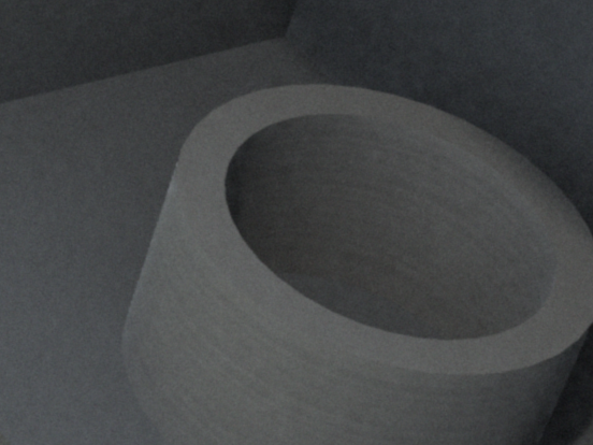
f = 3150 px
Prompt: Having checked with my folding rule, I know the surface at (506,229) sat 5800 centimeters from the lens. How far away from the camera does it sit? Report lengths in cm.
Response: I think there's been a mix-up: it looks like 71.8 centimeters, not 5800 centimeters.

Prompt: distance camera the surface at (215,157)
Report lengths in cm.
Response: Maybe 68.9 centimeters.

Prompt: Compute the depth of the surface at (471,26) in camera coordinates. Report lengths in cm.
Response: About 76.9 centimeters.

